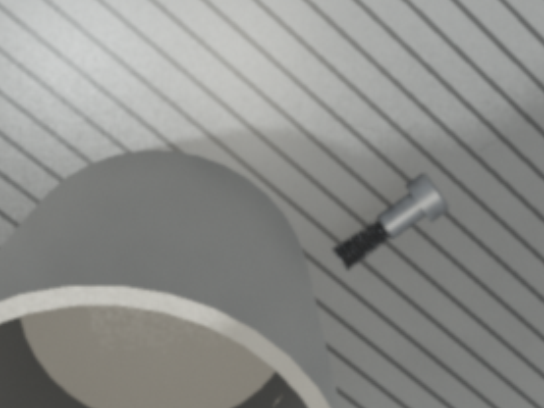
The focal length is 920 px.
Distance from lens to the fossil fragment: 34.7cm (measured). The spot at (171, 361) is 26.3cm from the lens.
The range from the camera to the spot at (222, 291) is 15.3cm.
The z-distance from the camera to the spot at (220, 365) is 26.4cm.
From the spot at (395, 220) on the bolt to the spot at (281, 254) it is 5.2cm.
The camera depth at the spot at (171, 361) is 26.3cm.
